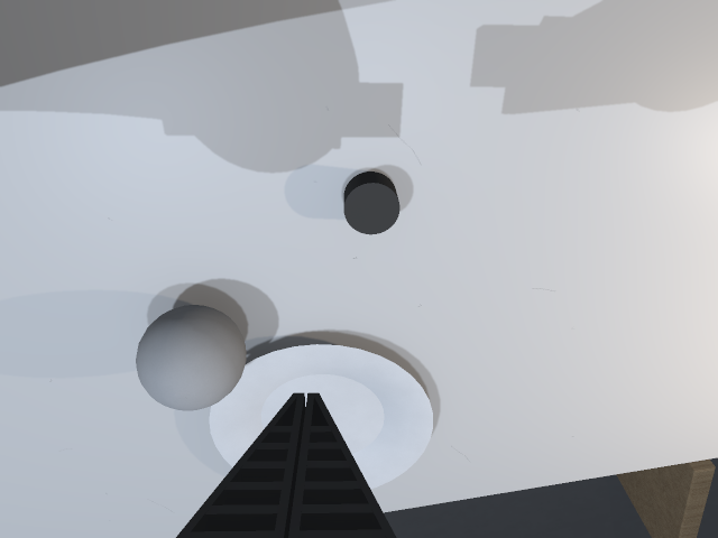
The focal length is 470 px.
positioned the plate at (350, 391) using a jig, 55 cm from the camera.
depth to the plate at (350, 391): 55 cm
